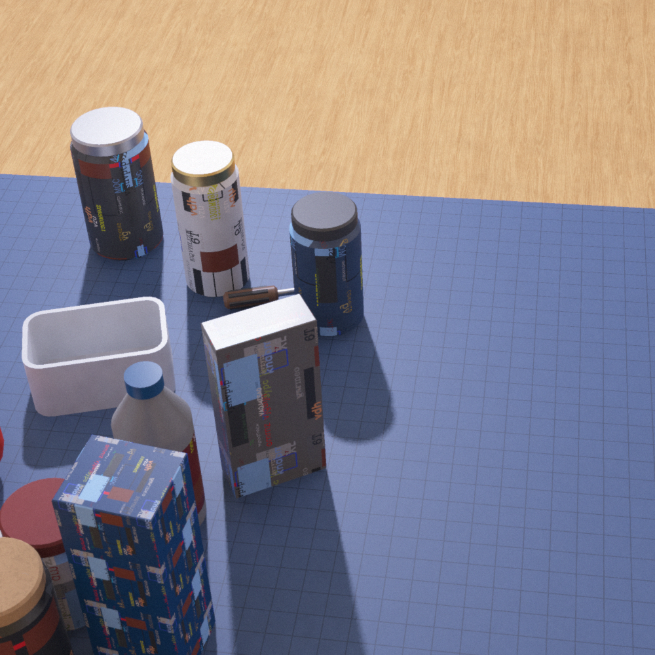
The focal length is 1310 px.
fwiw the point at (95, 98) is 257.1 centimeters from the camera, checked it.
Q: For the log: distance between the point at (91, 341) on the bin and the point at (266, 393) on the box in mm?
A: 232
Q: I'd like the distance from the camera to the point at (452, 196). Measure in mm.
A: 2269
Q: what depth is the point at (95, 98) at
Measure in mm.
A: 2571
